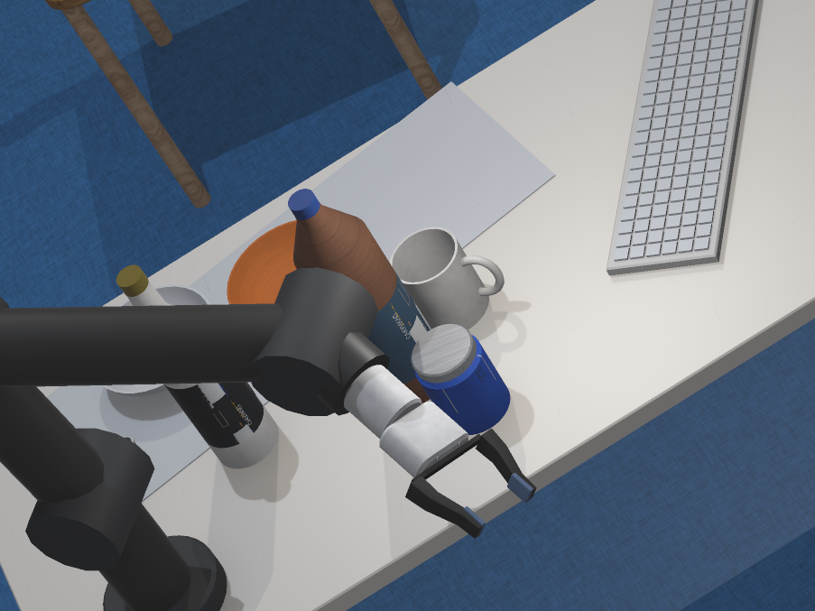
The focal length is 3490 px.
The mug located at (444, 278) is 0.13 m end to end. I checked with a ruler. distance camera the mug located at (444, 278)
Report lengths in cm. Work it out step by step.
True size: about 13.0 cm, as given
Endpoints: (396, 248), (485, 312)
Size in the image = sqrt((485 - 396)^2 + (312 - 248)^2) = 110 px
Depth = focal length * true size / size in the image = 3490 * 13.0 / 110 = 412.5 cm
